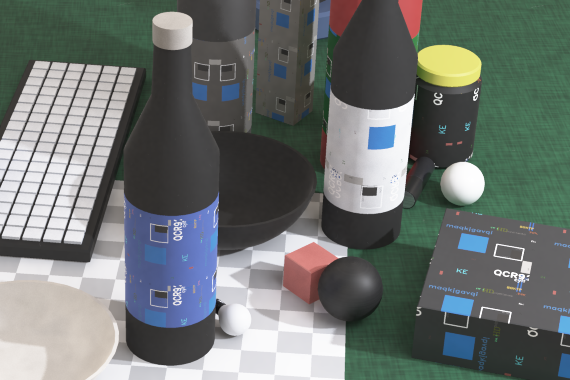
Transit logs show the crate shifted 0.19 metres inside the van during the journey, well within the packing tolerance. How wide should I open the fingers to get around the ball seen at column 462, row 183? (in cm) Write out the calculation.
Depth ≈ 150.8 cm
Edges: (440, 183), (484, 183)
Size in pixels = 484 - 440 = 44 px
Focal length ≈ 1550 px
Real size = depth × size in pixels / focal length = 150.8 × 44 / 1550 = 4.3 cm
